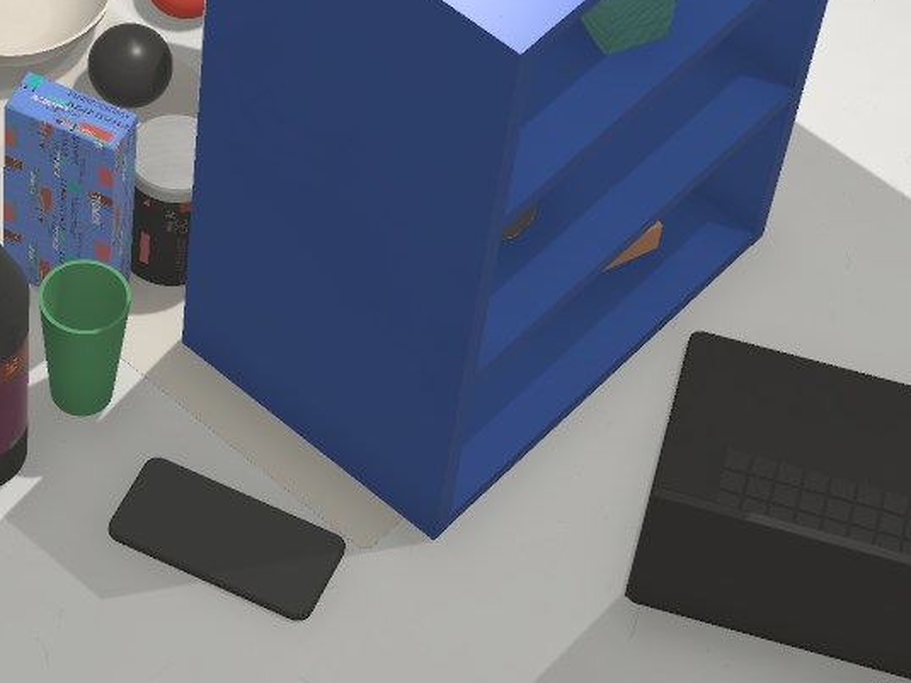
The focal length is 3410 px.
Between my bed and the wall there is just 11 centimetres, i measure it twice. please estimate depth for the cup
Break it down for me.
Physical size ≈ 5.6 cm
Endpoints: (43, 337), (123, 337)
Size in the image = 123 - 43 = 80 px
Depth = focal length · physical size / size in the image = 3410 · 5.6 / 80 = 238.7 cm
